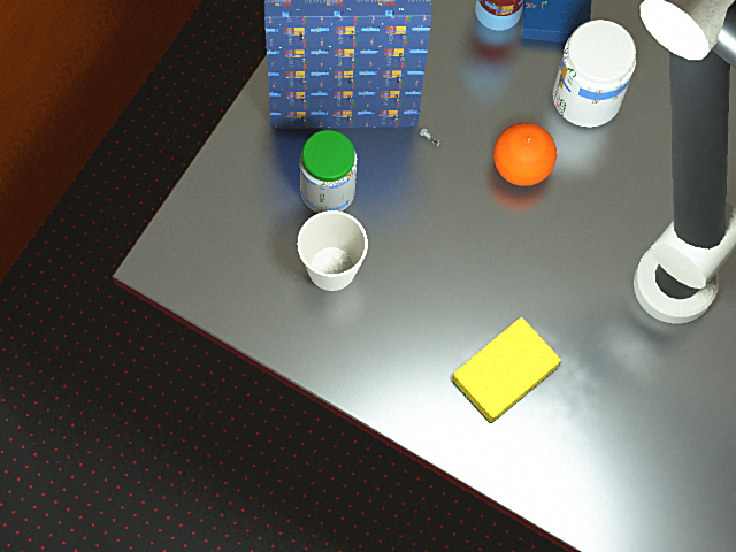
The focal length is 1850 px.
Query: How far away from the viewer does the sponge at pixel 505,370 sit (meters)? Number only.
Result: 2.21
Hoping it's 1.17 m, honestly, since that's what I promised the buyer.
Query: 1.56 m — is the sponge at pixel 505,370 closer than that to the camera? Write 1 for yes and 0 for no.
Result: 0
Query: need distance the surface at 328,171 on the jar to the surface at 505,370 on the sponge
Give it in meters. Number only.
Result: 0.32
